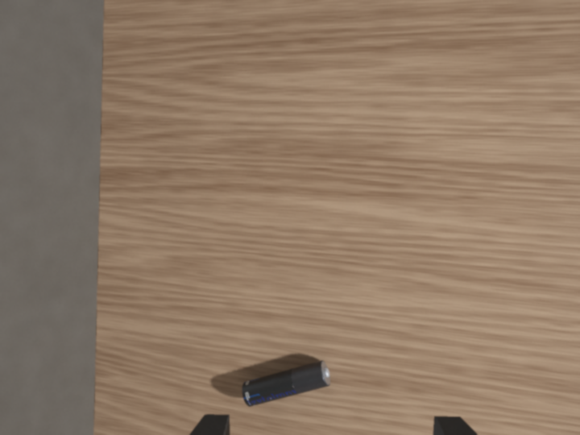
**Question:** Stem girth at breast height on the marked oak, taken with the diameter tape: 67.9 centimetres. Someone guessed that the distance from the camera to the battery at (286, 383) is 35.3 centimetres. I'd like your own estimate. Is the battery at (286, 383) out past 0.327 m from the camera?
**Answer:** no

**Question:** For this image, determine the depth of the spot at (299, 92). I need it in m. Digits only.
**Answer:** 0.266

